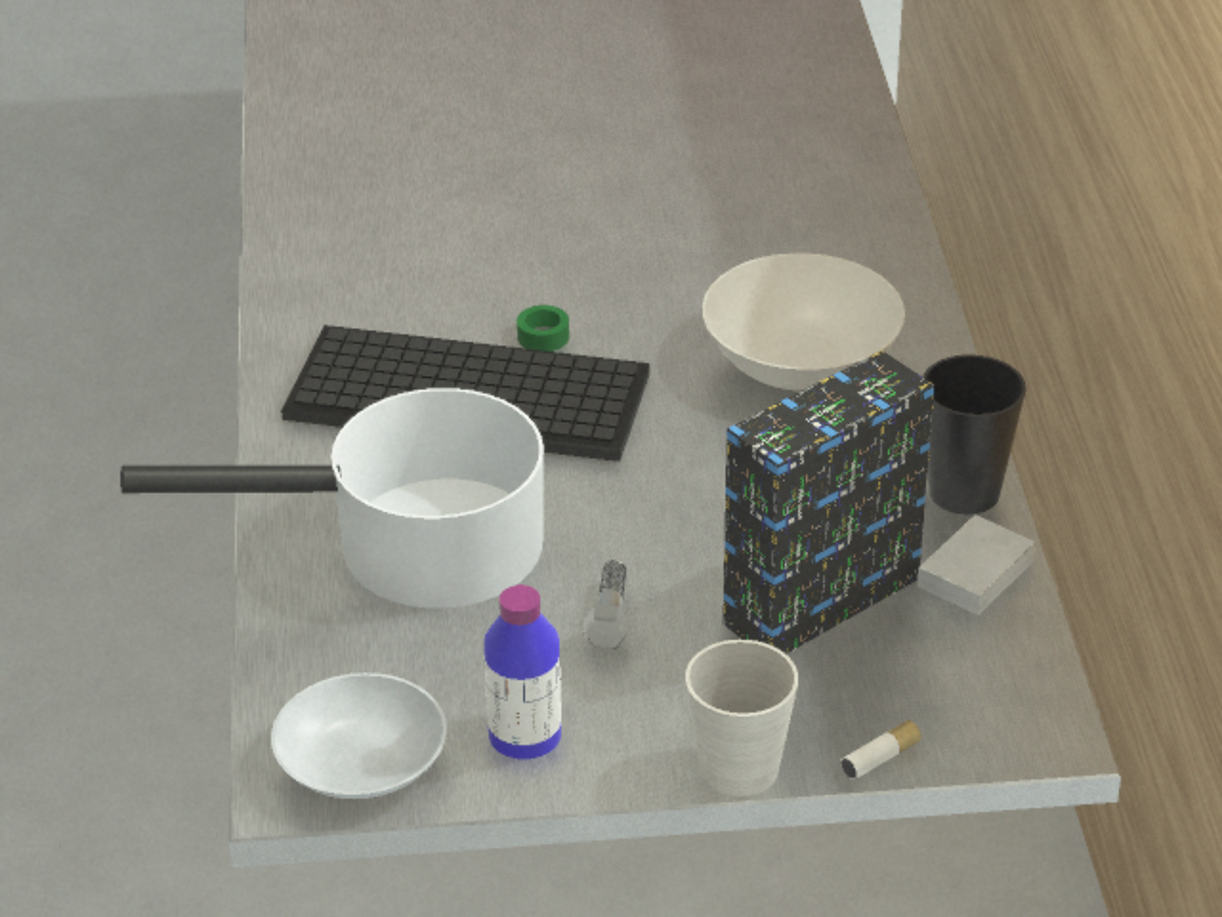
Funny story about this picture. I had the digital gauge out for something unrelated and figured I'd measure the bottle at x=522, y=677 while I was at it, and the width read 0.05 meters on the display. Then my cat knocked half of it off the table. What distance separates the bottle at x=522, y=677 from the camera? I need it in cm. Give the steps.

Actual size = 5.0 cm, as given
Opposite edges: (485, 673), (557, 670)
Apparent size = sqrt((557 - 485)^2 + (673 - 670)^2) = 72 px
Focal length: about 2800 px
Depth = focal length * actual size / apparent size = 2800 * 5.0 / 72 = 194.4 cm
